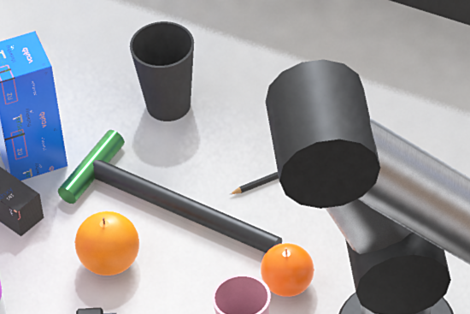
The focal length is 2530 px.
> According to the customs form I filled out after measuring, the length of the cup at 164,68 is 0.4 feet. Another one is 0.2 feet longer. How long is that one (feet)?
0.6 feet
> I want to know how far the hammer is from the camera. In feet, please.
about 10 feet
